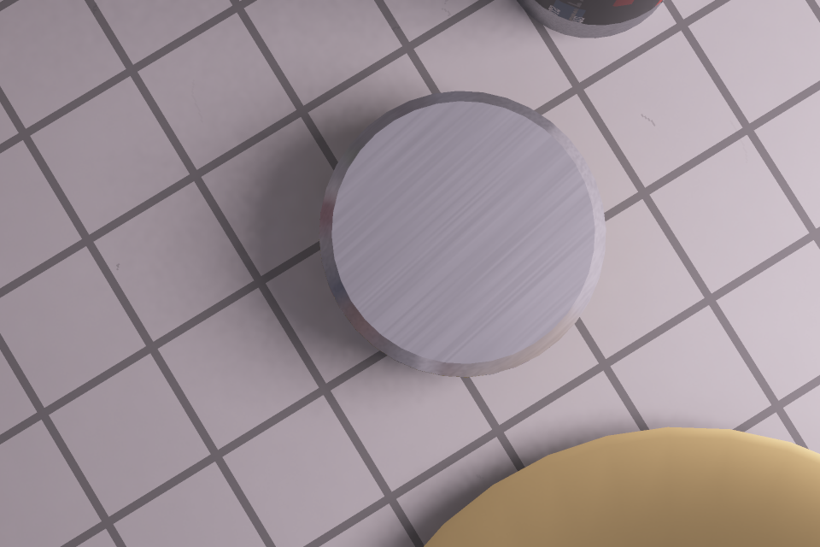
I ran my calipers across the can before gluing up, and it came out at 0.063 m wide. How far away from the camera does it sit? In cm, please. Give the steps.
Real size = 6.3 cm, as given
Edges: (334, 297), (590, 170)
Apparent size = sqrt((590 - 334)**2 + (297 - 170)**2) = 286 px
Focal length ~ 1040 px
Distance from the camera = focal length * real size / apparent size = 1040 * 6.3 / 286 = 22.9 cm
